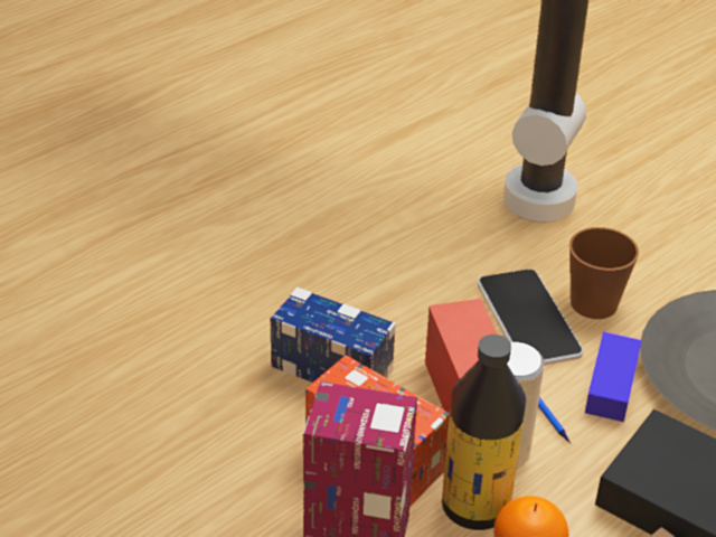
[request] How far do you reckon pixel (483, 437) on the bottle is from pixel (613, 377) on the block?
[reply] About 26.4cm.
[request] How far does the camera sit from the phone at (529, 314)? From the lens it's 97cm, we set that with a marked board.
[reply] 97cm.
